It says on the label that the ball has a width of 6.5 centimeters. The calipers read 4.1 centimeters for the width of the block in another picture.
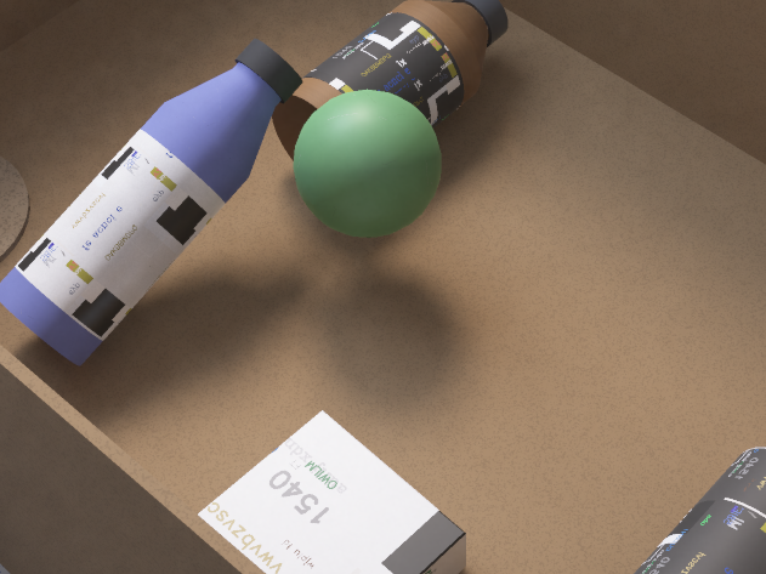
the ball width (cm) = 6.5
